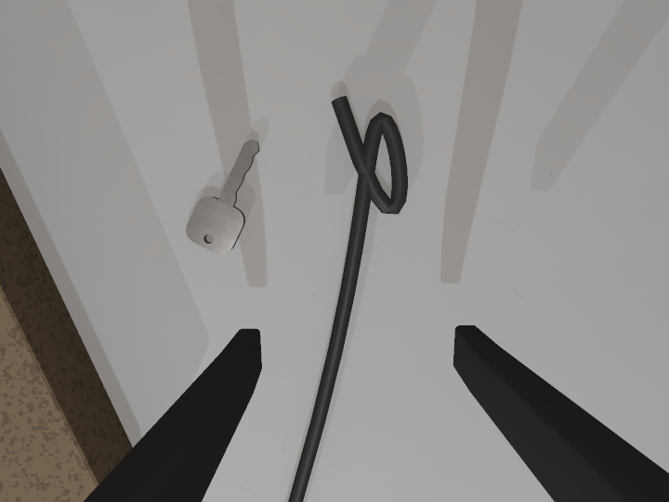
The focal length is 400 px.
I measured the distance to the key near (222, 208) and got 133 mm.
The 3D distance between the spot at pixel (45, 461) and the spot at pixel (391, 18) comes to 176 mm.
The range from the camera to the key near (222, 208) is 133 mm.
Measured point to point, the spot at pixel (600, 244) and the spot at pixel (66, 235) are 183 mm apart.
